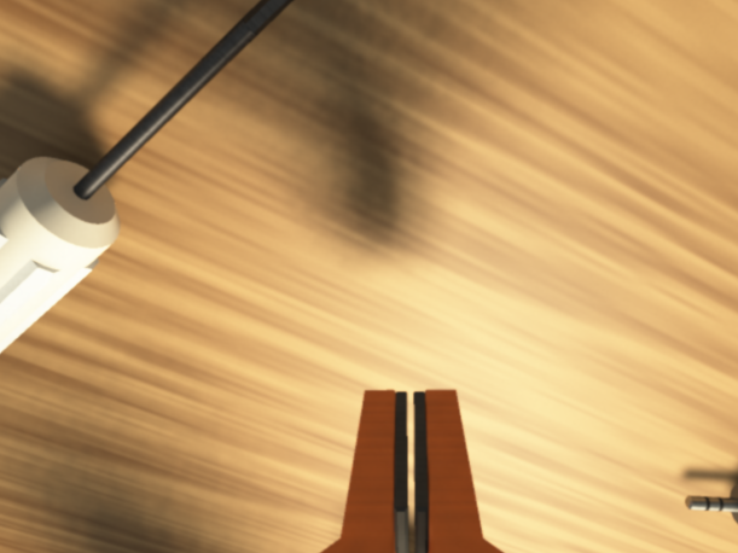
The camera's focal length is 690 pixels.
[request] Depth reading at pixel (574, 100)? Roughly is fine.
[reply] About 12 centimetres.
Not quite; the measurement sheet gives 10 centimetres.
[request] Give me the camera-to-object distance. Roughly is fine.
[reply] 10 centimetres.
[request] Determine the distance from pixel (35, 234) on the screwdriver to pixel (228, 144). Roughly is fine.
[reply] About 3 centimetres.
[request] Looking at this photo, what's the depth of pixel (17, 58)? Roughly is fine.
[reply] About 10 centimetres.
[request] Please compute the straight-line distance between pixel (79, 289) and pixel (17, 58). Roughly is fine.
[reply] About 4 centimetres.
